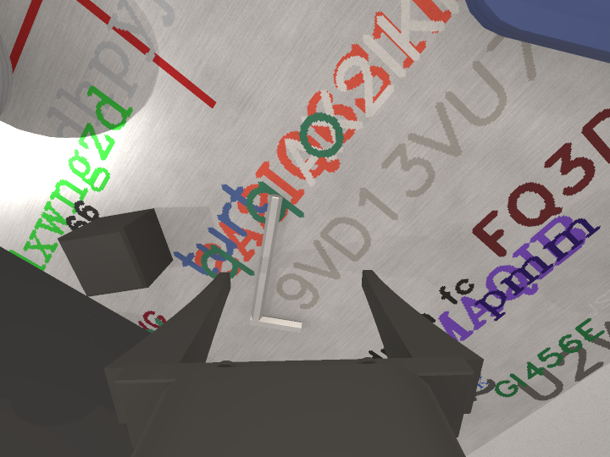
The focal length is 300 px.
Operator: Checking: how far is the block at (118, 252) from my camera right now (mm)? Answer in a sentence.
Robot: The z-distance from the camera to the block at (118, 252) is 126mm.
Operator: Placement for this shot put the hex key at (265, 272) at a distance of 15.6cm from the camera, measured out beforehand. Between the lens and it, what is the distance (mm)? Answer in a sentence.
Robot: Along the camera's viewing axis, the hex key at (265, 272) is 156mm out.
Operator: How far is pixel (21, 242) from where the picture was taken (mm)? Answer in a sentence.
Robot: Pixel (21, 242) has a depth from the camera of 157mm.
